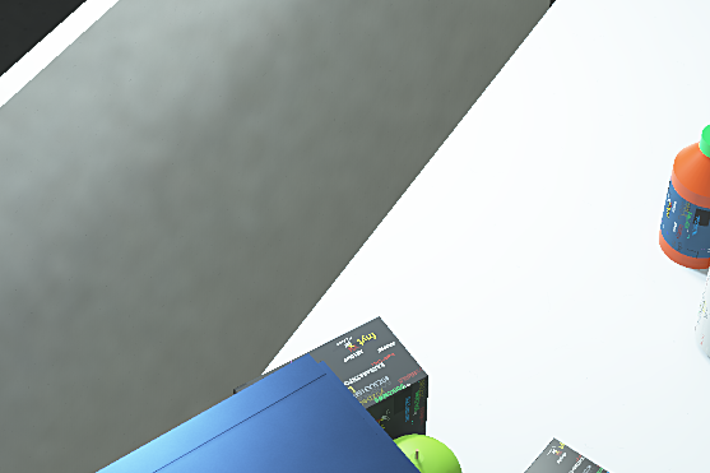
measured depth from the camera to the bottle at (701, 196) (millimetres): 1292
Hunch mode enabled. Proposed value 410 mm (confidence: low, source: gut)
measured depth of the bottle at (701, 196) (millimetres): 1292
